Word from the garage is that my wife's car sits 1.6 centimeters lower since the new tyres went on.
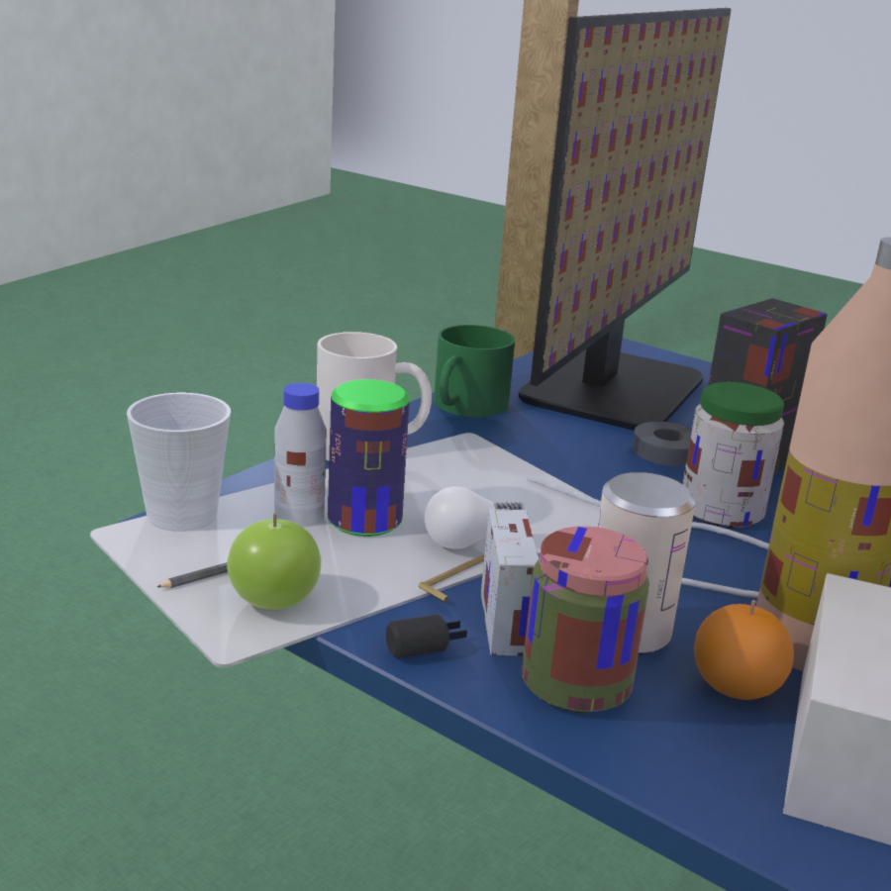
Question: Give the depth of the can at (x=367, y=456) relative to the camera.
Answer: 93 centimeters

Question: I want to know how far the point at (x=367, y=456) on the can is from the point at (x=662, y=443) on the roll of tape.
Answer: 36.5 centimeters

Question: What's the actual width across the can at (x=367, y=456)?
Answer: 6.4 centimeters

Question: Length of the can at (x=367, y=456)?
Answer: 13.3 centimeters

